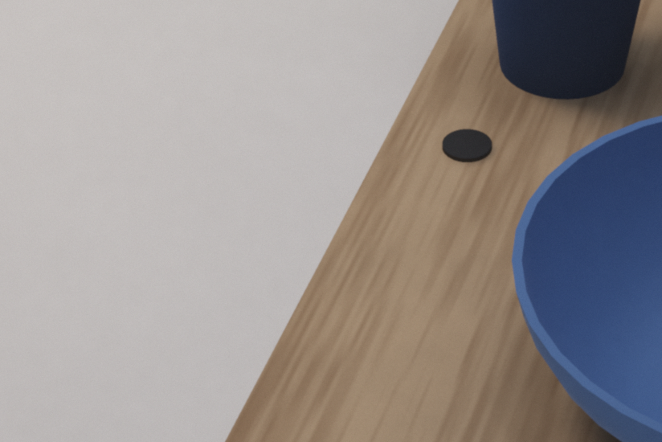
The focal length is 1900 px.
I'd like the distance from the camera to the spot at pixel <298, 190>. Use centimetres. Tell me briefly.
67.3cm or so.
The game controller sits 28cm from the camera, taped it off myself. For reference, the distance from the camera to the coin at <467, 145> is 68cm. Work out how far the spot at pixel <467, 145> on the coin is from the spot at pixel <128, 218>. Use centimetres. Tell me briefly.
12.4cm
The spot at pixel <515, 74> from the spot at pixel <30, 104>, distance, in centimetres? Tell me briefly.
Straight line: 18.1cm.
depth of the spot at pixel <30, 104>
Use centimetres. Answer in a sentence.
That's 71.2cm.
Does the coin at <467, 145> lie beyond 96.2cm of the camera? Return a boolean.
False
